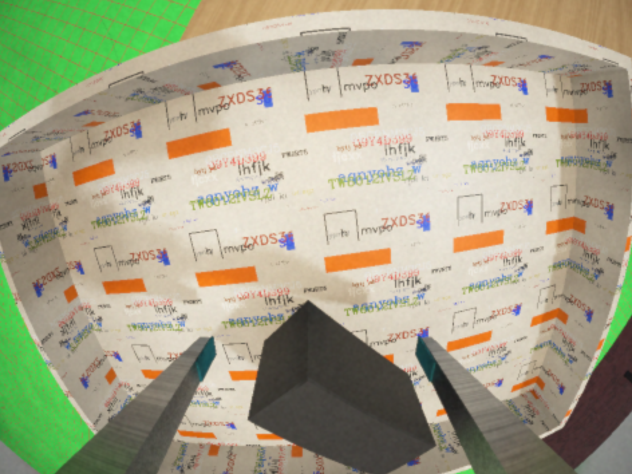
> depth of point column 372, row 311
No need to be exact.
Somewhere near 14 cm.
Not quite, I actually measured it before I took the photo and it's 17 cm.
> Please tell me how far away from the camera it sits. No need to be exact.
The camera is 17 cm from point column 372, row 311.
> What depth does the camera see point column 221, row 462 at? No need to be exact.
The camera is 19 cm from point column 221, row 462.
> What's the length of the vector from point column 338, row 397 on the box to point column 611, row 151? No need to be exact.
It comes to 20 cm.
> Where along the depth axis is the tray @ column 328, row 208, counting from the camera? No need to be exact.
The depth is 15 cm.
